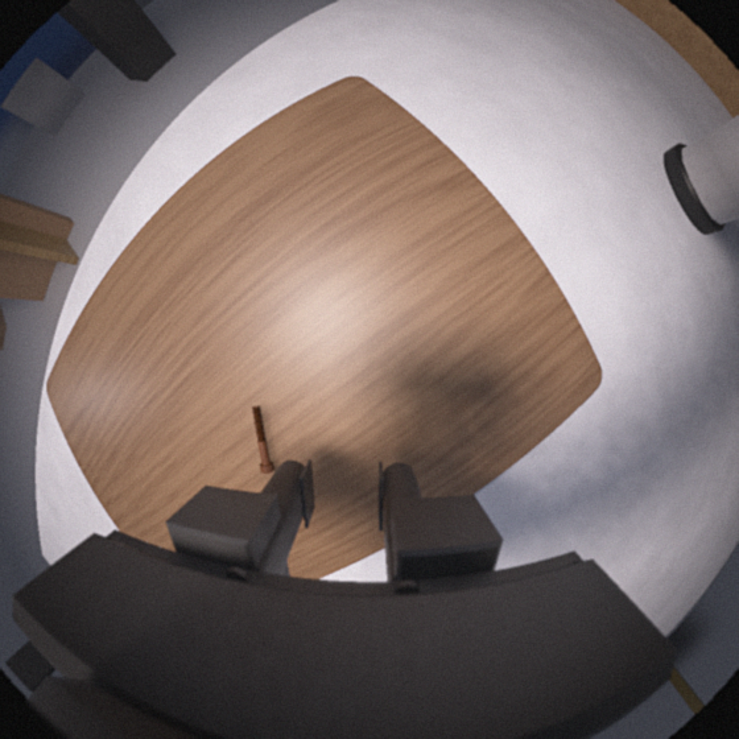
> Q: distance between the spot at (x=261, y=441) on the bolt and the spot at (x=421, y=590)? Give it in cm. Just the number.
11.4
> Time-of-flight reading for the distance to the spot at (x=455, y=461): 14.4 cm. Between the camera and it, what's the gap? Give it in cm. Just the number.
14.4
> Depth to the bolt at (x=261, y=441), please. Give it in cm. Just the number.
14.1
